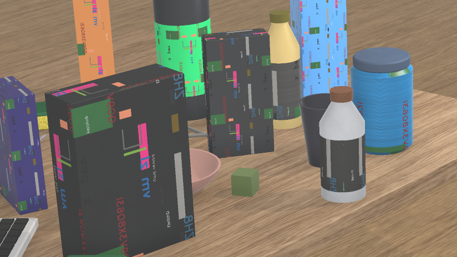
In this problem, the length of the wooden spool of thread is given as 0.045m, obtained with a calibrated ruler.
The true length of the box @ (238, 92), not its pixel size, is 0.18m.
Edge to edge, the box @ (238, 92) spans 0.1m.
